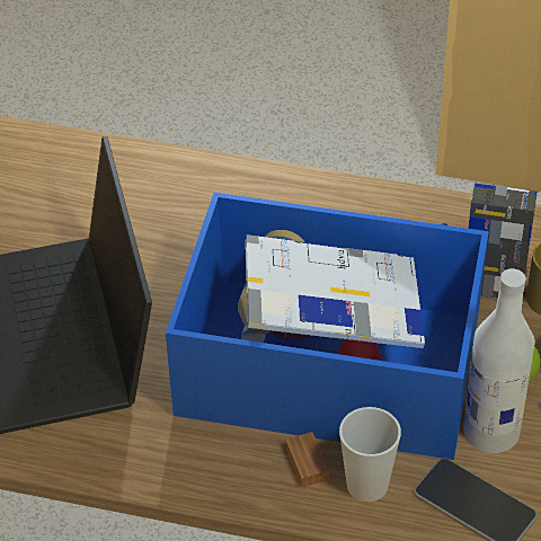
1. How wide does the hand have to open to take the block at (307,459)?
4 cm
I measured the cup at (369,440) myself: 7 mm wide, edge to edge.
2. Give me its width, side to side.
I think there's been a mix-up: it looks like 7 cm, not 7 mm.
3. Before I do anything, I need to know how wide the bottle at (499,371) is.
7 cm
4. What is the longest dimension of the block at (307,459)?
7 cm
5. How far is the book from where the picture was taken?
209 cm
